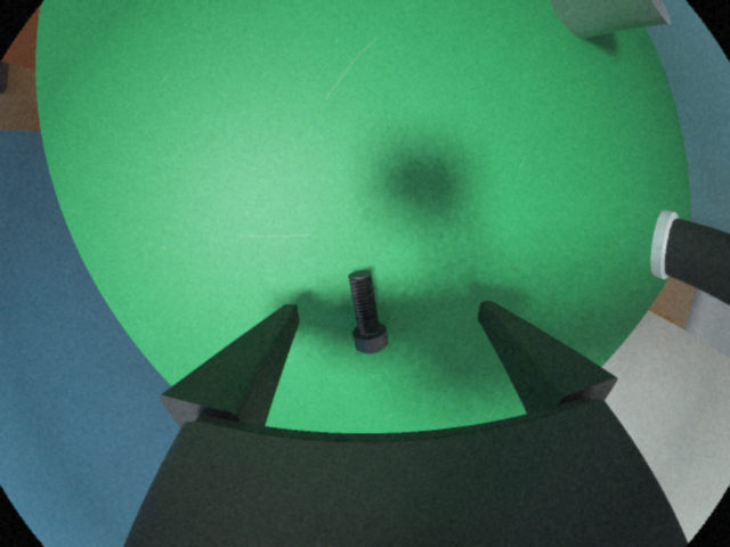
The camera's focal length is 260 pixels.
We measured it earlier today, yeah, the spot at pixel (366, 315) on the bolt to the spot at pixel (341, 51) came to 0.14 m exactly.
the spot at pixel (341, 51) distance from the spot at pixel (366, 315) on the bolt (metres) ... 0.14
